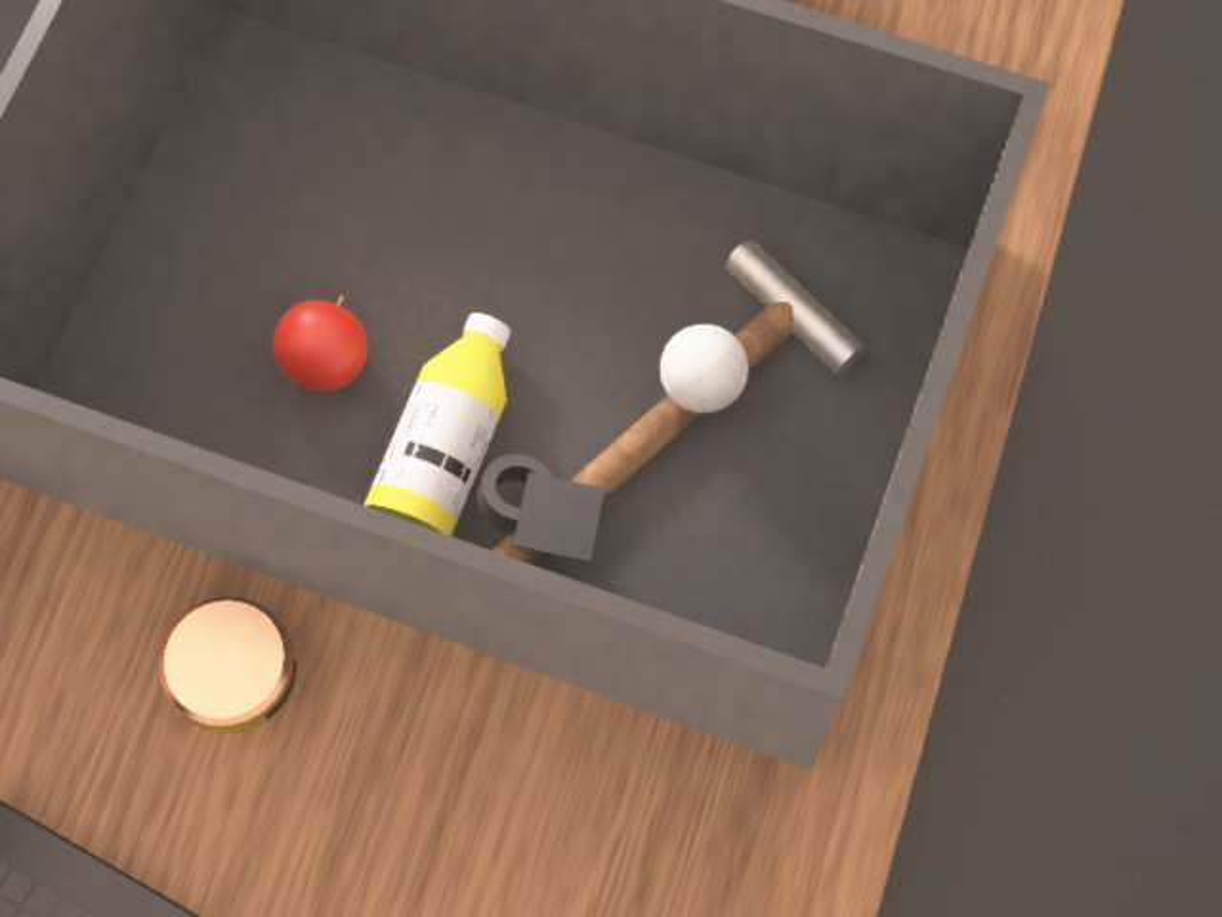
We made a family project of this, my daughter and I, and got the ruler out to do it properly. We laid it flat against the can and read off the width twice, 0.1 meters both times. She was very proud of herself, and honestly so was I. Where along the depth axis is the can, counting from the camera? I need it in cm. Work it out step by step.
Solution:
Physical size = 10.0 cm (from the question)
Edge pixels: (180, 617), (276, 713)
Size in the image = √((276 - 180)² + (713 - 617)²) = 136 px
Focal length ≈ 1990 px
Distance = focal length · physical size / size in the image = 1990 · 10.0 / 136 = 146.3 cm
